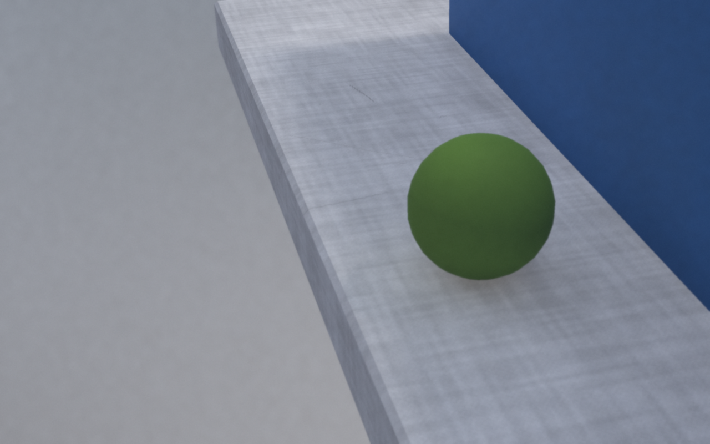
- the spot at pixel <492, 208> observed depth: 25.8 cm.
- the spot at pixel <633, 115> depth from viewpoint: 29.6 cm.
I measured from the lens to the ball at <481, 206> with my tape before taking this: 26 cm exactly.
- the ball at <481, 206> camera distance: 26 cm.
